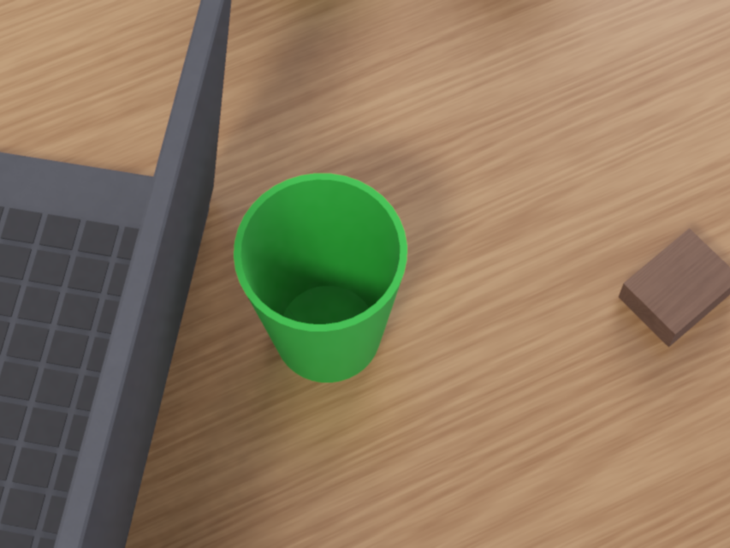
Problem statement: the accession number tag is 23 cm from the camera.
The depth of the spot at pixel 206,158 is 62.2 cm.
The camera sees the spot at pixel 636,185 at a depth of 72.5 cm.
